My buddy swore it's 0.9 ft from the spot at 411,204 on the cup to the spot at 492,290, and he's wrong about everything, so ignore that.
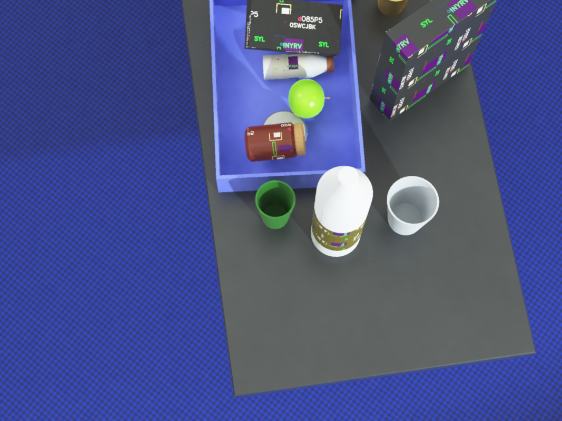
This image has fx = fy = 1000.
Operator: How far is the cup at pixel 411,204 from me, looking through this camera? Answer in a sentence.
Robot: The distance from the camera to the cup at pixel 411,204 is 5.9 ft.
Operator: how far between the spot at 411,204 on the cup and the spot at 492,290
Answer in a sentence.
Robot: The Euclidean distance from the spot at 411,204 on the cup to the spot at 492,290 measures 0.7 ft.
